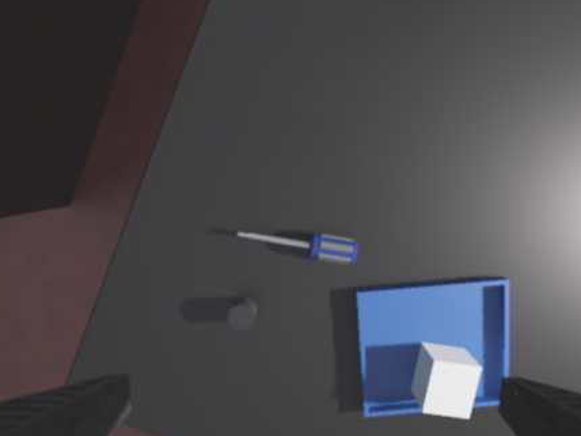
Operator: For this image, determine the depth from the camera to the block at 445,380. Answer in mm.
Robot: 397
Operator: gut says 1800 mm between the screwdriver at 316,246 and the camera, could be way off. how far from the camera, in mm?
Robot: 408
